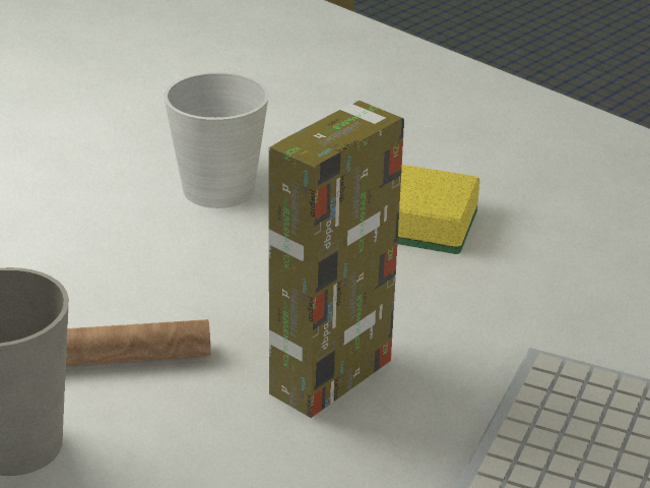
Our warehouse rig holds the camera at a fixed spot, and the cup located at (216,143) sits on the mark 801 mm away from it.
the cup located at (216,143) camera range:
801 mm
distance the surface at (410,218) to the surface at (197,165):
125 mm
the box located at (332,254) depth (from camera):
635 mm
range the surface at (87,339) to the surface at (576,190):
320 mm
